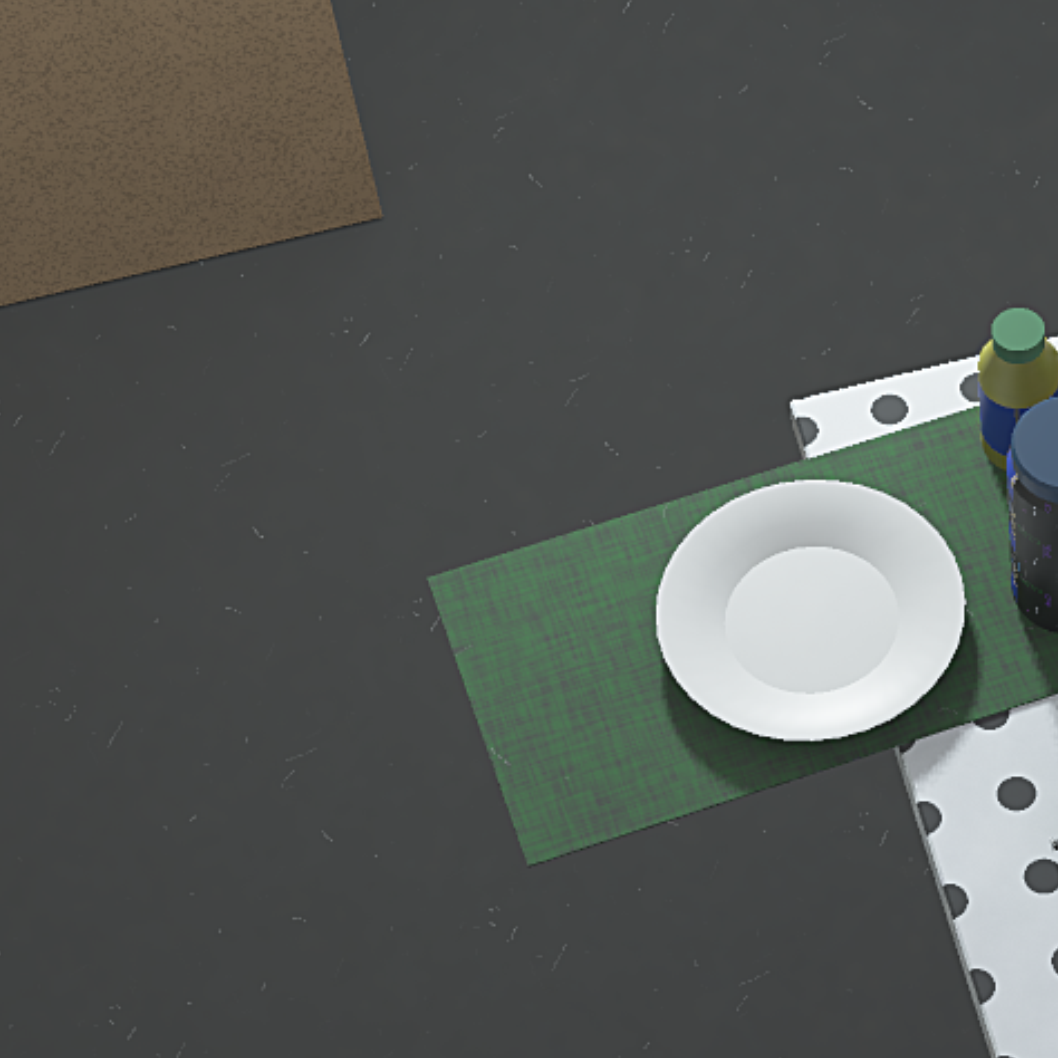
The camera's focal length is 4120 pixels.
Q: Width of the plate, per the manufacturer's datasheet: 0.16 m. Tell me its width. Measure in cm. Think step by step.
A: Physical span ≈ 16.0 cm (from the question)
Answer: 16.0 cm
